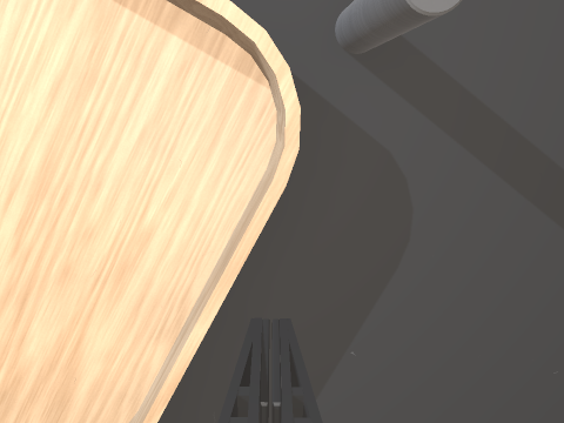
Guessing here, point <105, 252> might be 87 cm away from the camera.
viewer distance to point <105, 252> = 20.3 cm
